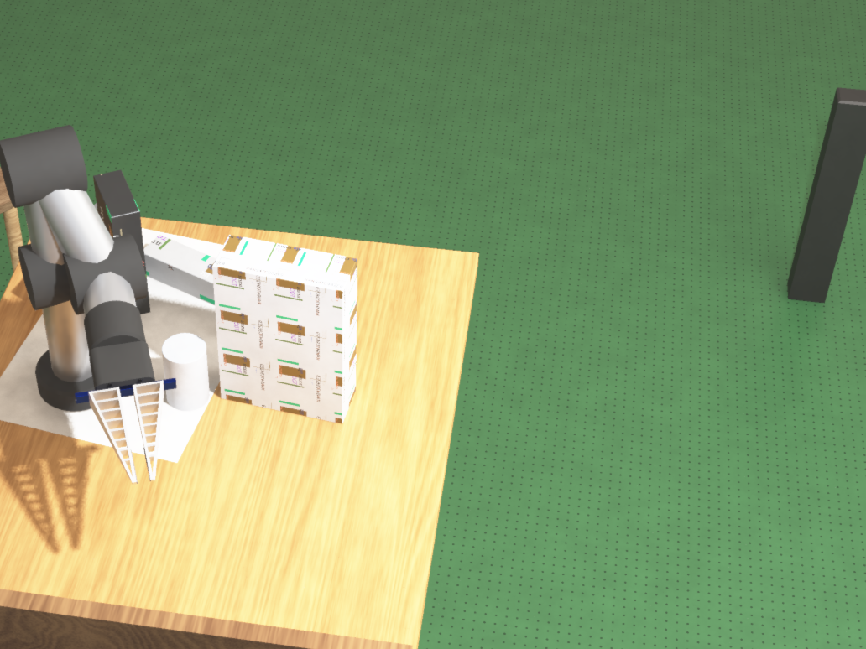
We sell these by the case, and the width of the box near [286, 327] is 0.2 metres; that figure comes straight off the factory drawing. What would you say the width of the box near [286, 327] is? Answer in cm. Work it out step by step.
True span = 20.0 cm (from the question)
There's nothing to calculate: the width is 20.0 cm.
